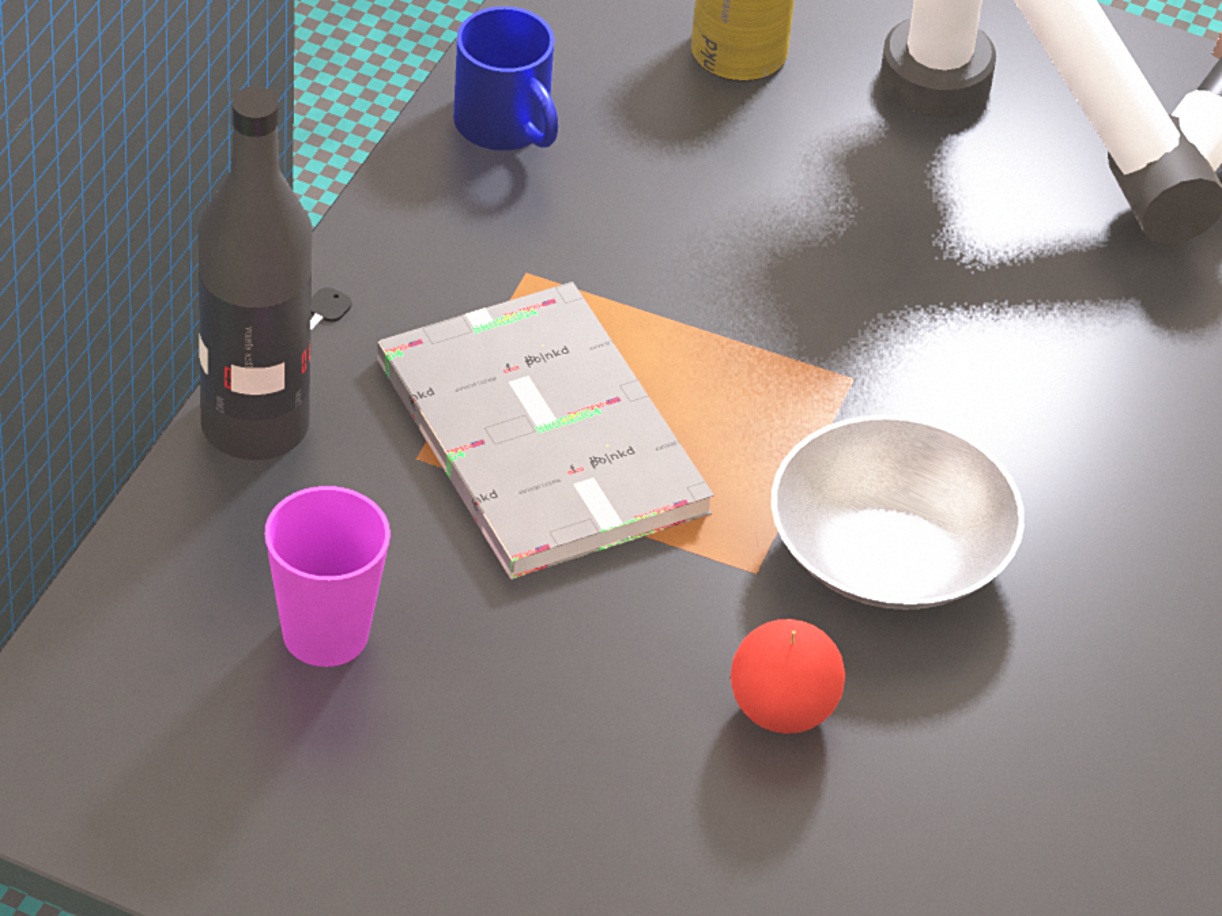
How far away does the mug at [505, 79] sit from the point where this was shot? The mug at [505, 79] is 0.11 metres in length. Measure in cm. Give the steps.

Physical size = 11.0 cm (your figure)
Edge pixels: (505, 7), (505, 150)
Size in the image = 150 - 7 = 143 px
Focal length ≈ 4260 px
Depth = focal length * physical size / size in the image = 4260 * 11.0 / 143 = 327.7 cm
